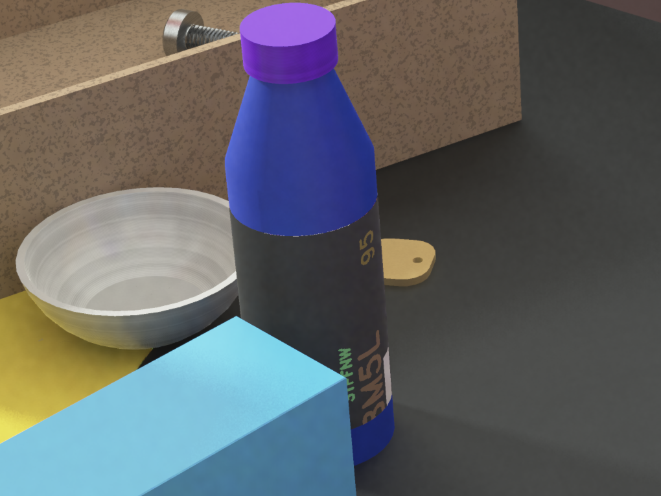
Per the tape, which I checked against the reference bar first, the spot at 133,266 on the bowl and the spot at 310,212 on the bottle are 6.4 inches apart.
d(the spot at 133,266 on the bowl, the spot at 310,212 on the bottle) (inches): 6.4
